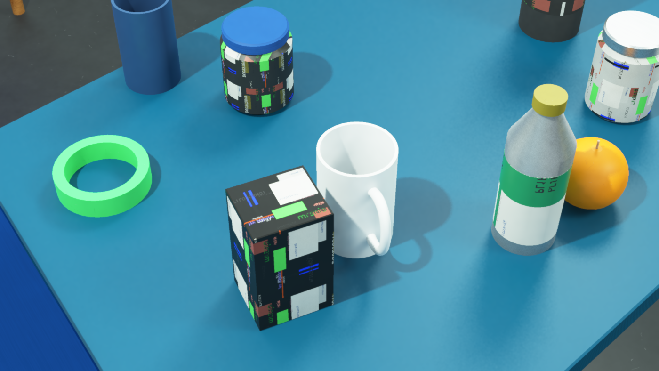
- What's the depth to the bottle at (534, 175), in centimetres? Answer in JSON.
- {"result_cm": 91.4}
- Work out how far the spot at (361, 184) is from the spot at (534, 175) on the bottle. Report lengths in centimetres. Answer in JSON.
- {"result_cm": 15.8}
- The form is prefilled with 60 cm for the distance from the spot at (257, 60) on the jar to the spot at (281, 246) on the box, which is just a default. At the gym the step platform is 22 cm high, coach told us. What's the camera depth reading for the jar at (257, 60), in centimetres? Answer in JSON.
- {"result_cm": 108}
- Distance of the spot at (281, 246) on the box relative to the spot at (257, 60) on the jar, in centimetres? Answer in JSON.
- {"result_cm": 29.4}
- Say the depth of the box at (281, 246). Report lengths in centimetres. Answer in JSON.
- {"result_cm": 85.7}
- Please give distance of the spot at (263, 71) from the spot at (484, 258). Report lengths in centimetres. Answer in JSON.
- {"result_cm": 31.6}
